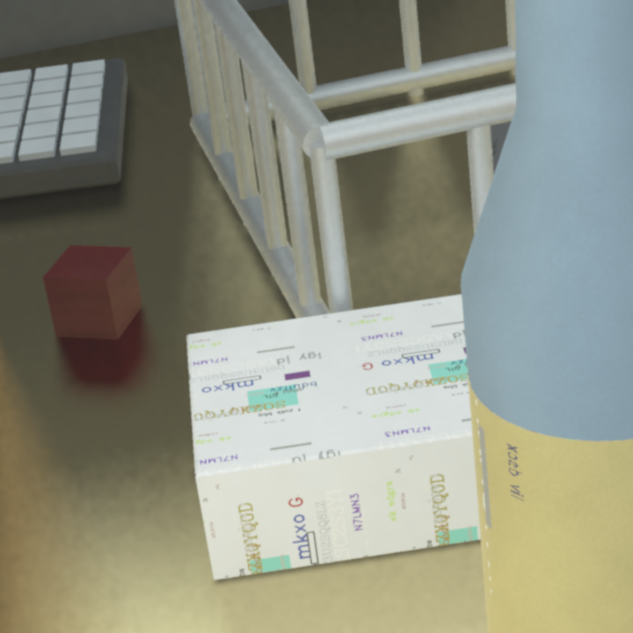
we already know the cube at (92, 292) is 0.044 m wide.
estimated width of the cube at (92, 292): 0.044 m
